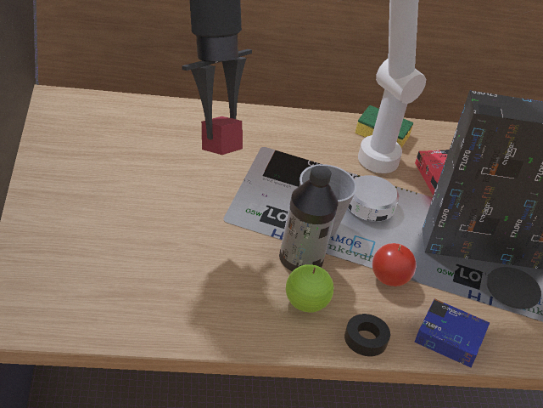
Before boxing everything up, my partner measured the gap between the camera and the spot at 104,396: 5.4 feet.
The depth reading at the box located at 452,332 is 3.6 feet.
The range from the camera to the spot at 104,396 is 5.4 feet.
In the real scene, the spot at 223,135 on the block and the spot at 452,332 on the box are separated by 1.2 feet, point to point.
